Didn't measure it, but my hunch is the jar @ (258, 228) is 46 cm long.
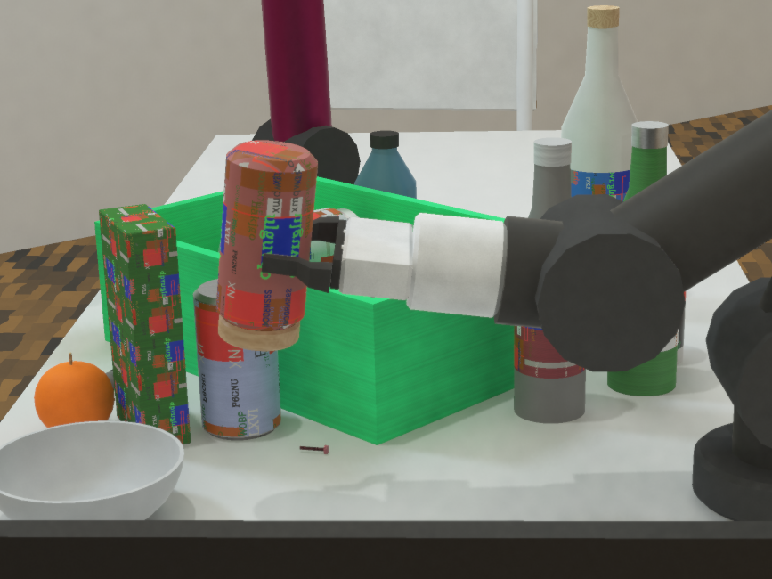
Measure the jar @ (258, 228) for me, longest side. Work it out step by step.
Distance ≈ 104.3 cm
Edge pixels: (259, 350), (273, 141)
Size in pixels = √((273 - 259)² + (350 - 141)²) = 209 px
Focal length ≈ 1520 px
Physical size = distance × size in pixels / focal length = 104.3 × 209 / 1520 = 14.3 cm
